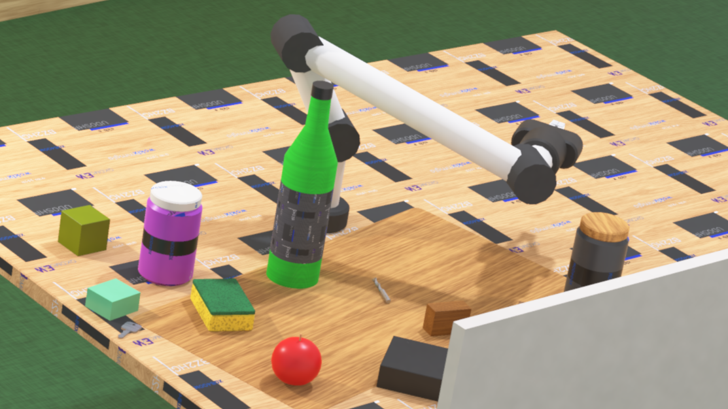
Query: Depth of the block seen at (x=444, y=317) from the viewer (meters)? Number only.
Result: 3.68
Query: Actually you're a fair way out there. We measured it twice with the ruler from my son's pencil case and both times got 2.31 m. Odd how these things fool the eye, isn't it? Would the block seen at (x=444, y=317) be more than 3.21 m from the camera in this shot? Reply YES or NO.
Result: NO
